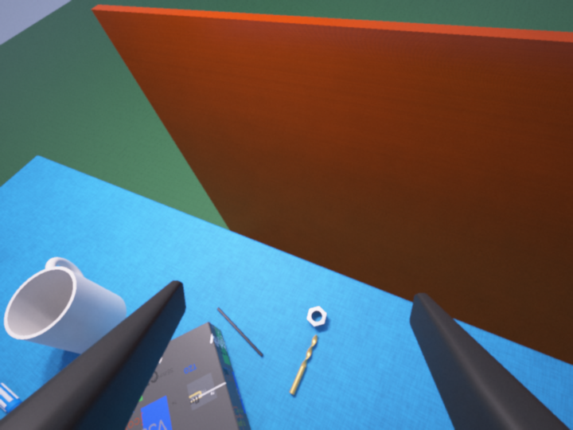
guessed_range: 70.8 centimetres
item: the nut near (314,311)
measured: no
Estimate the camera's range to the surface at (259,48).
51.1 centimetres
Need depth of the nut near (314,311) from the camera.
34.1 centimetres
